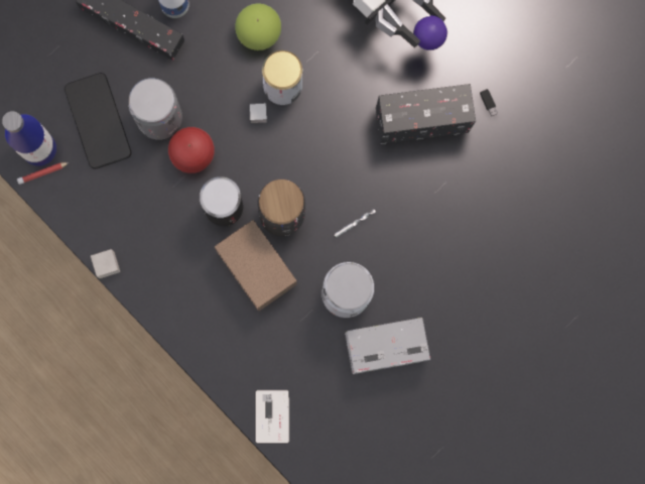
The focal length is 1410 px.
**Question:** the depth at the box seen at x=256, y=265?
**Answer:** ~2.3 metres

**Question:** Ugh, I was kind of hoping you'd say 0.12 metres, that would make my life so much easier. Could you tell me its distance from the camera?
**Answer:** ~2.3 metres

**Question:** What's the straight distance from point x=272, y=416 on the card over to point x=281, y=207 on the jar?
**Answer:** ~0.36 metres

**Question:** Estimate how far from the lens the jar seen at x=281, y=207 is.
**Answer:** ~2.24 metres

